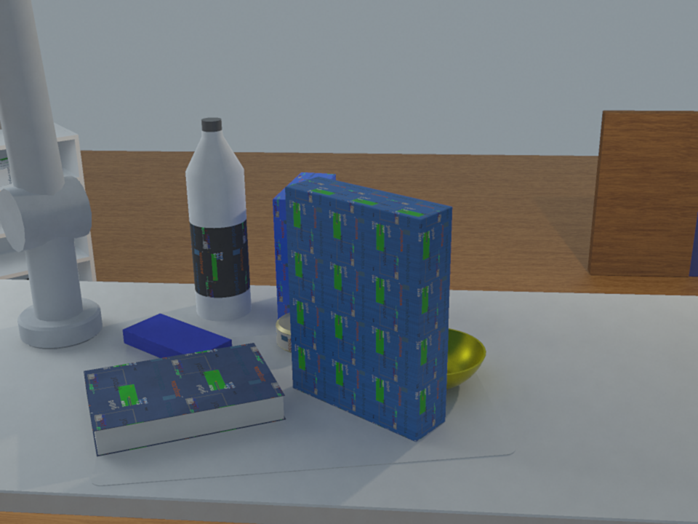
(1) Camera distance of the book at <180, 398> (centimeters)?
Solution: 107.1 cm
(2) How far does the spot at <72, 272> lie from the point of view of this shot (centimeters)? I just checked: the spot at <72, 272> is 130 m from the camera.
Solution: I think there's been a mix-up: it looks like 128.5 cm, not 130 m.
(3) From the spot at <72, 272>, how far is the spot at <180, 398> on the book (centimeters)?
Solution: 33.1 cm
